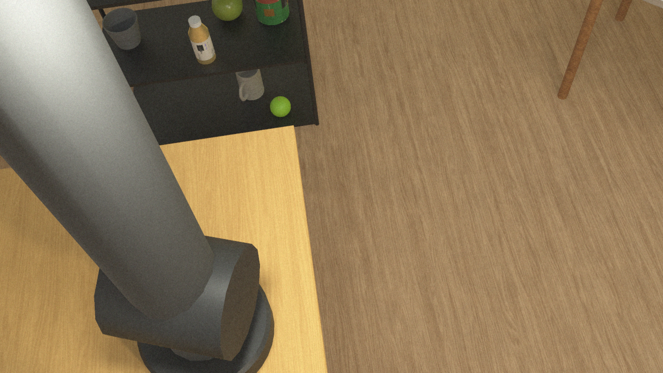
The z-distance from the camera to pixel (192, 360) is 0.67 m.
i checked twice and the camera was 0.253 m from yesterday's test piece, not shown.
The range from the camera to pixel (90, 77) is 0.339 m.
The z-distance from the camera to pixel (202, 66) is 1.716 m.
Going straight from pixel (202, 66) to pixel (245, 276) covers 1.202 m.
